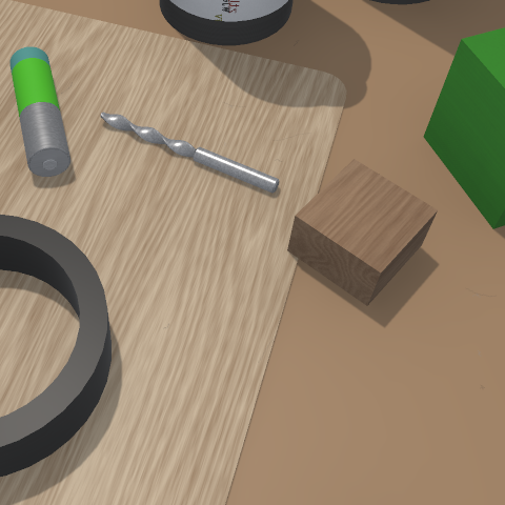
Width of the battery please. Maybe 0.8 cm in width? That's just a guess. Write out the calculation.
Depth ~ 34.2 cm
Opposite edges: (19, 115), (59, 107)
Apparent size = sqrt((59 - 19)**2 + (115 - 107)**2) = 41 px
Focal length ~ 790 px
Physical size = depth * apparent size / focal length = 34.2 * 41 / 790 = 1.8 cm
